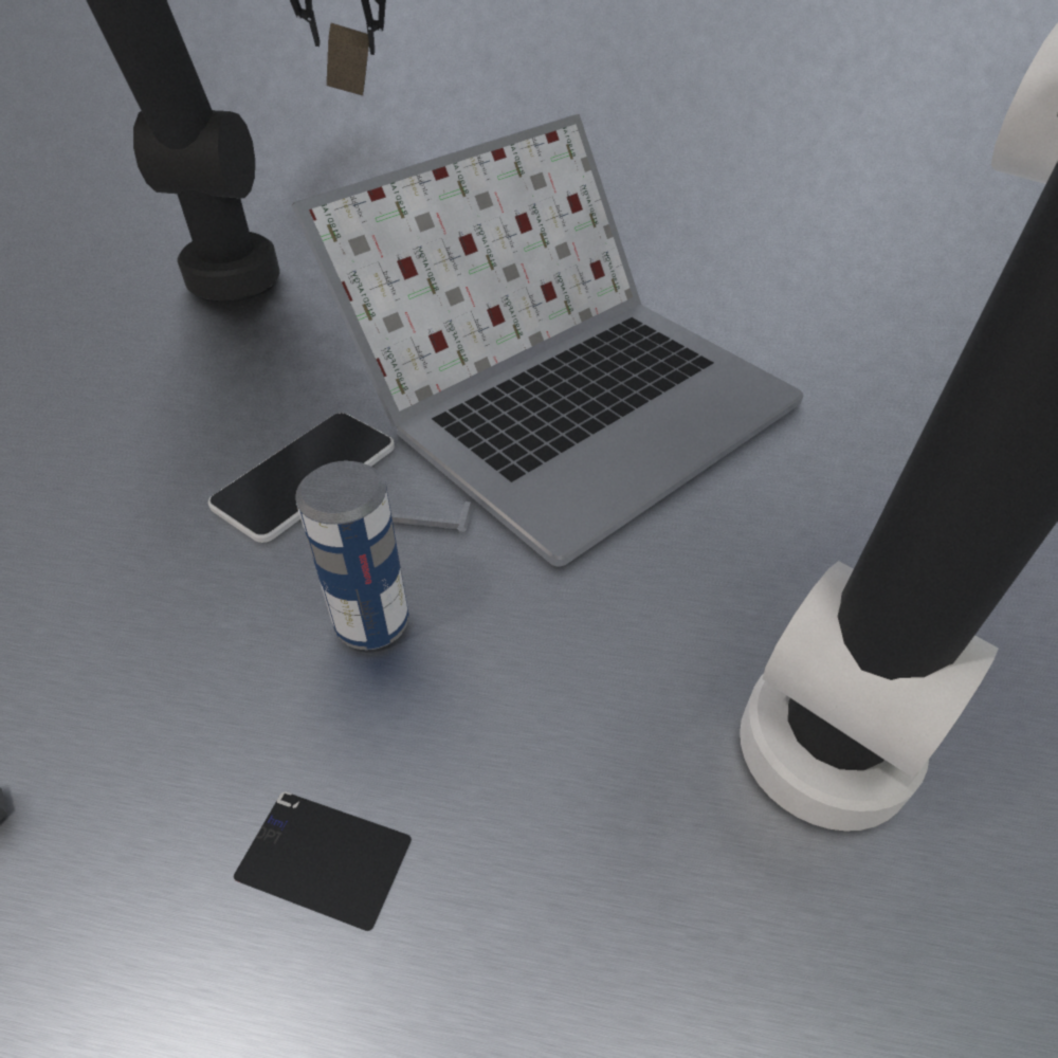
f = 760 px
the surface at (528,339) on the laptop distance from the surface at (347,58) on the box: 70 cm
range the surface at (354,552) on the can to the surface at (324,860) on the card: 18 cm
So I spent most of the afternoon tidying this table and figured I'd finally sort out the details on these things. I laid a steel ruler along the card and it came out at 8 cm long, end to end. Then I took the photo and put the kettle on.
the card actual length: 8 cm
